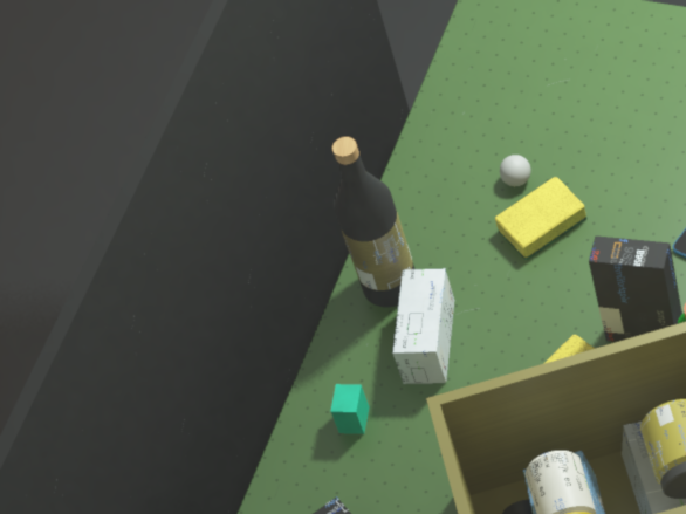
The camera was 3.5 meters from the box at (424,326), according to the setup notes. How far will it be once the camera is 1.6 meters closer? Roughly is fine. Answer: 1.9 meters.
